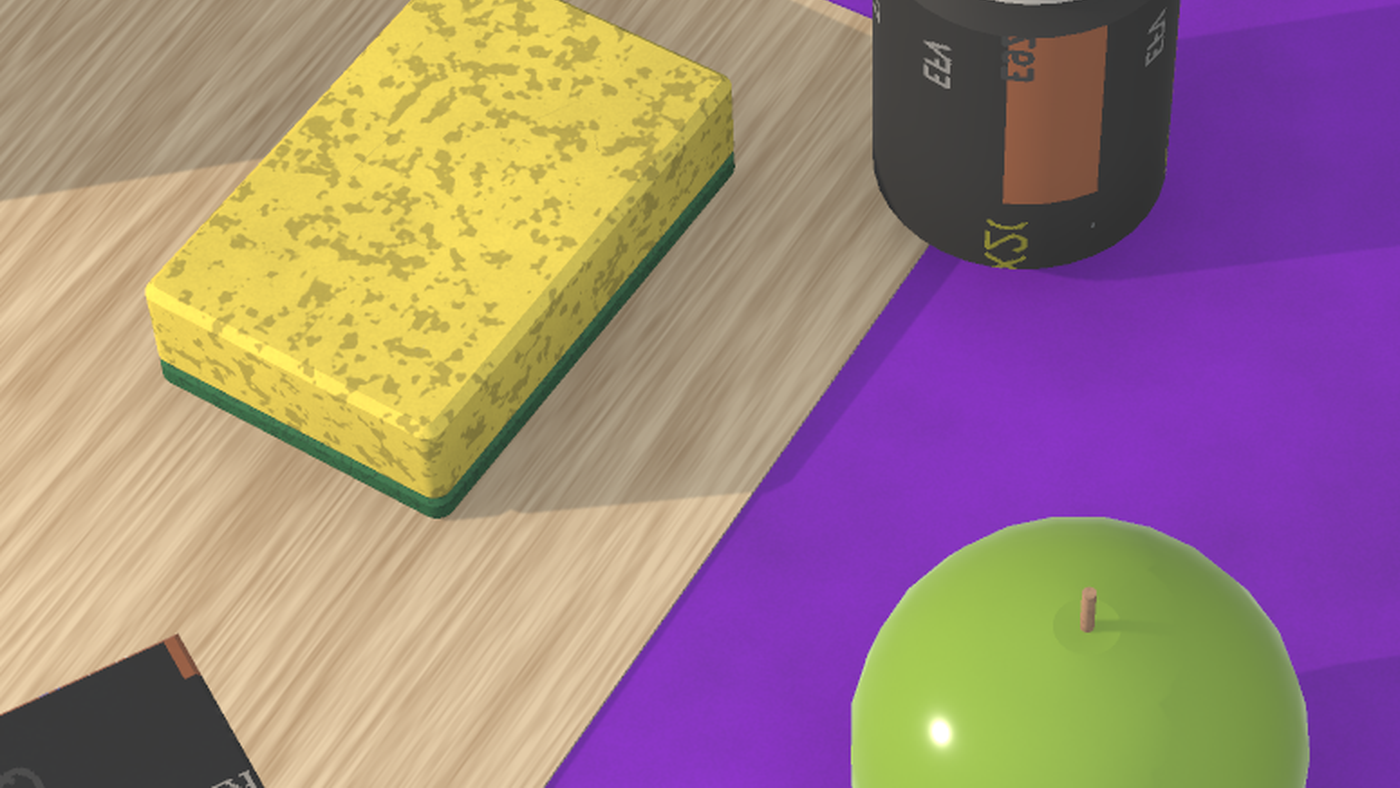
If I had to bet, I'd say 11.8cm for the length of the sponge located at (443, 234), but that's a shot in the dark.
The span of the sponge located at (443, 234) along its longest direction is 11.2cm.
